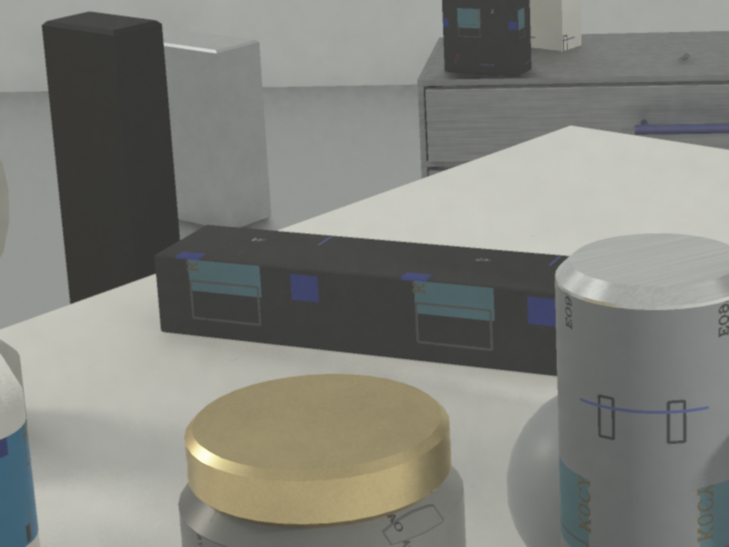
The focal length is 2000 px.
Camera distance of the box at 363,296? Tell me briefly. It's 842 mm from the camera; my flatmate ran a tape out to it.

842 mm.

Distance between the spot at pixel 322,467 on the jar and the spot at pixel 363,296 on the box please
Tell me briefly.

374 mm

